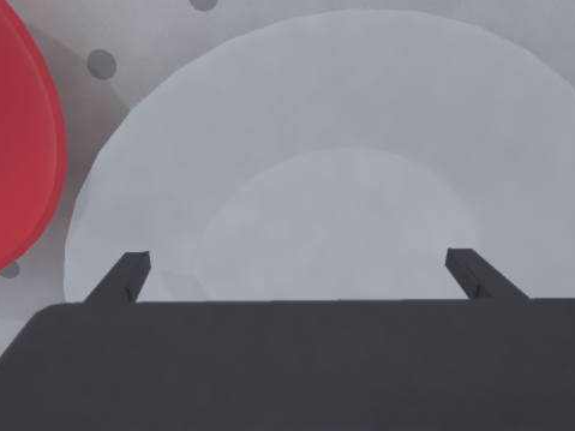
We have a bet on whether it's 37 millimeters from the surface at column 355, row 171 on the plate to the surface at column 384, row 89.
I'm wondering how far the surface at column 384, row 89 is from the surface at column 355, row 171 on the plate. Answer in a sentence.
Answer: Measured in 3D, the distance from the surface at column 355, row 171 on the plate to the surface at column 384, row 89 is 31 millimeters.
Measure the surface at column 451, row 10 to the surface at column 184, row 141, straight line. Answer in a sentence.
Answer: The straight-line distance between the surface at column 451, row 10 and the surface at column 184, row 141 is 96 millimeters.
